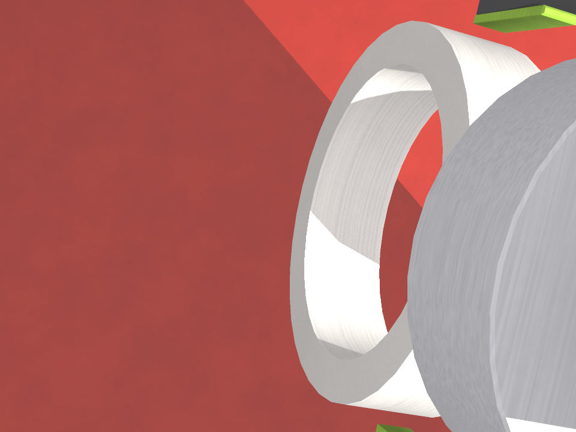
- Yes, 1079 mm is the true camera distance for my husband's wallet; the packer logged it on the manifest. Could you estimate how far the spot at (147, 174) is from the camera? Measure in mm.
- roughly 1150 mm
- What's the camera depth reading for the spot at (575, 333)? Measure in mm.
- roughly 139 mm
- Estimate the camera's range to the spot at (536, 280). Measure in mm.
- roughly 136 mm
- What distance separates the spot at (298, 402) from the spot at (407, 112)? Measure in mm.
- roughly 866 mm
